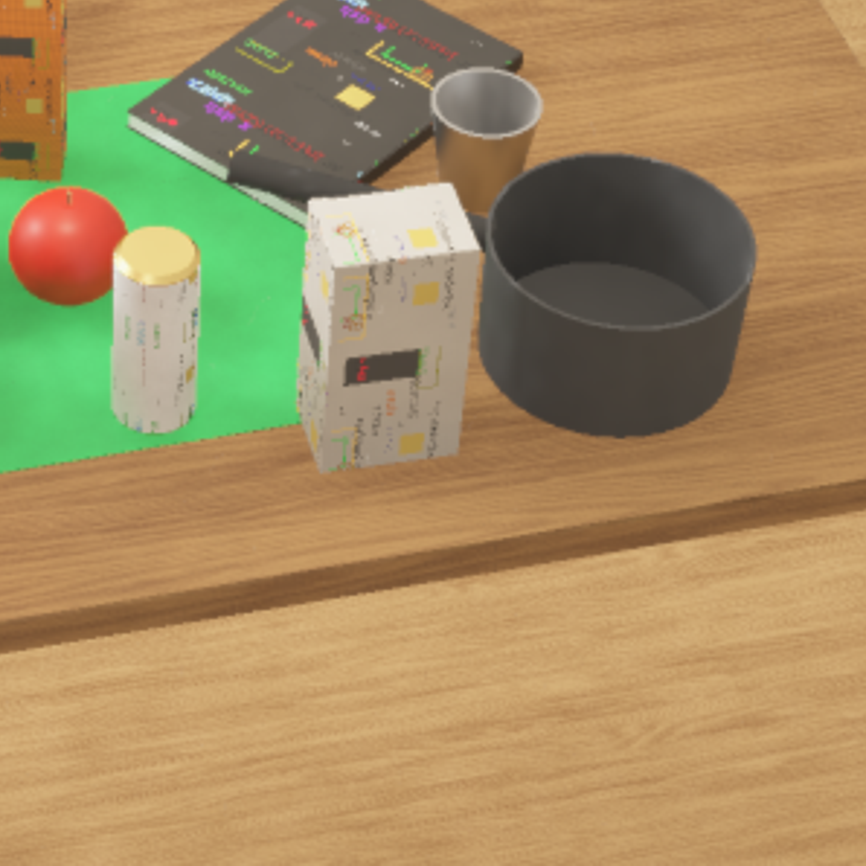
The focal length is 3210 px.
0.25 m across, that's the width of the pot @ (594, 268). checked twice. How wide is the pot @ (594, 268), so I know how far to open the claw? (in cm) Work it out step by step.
Actual span = 25.0 cm, as given
So the width is 25.0 cm.
